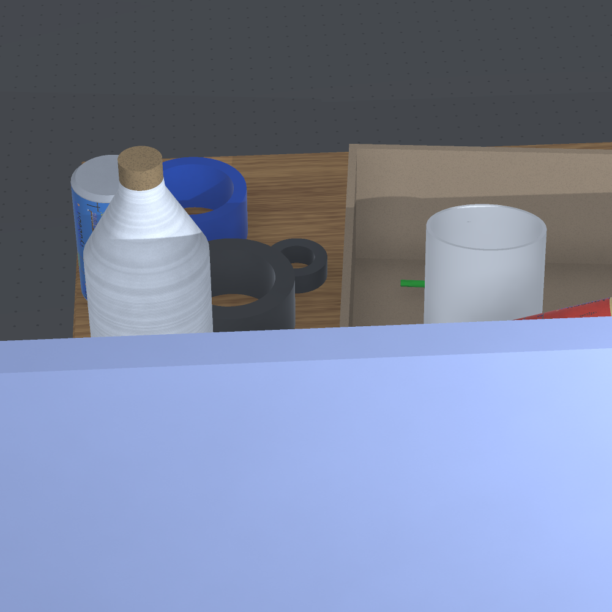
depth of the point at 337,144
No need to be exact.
320 centimetres.
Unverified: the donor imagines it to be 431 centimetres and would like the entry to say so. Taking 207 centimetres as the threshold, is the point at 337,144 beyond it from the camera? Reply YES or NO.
YES.
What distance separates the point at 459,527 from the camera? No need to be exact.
87 centimetres.
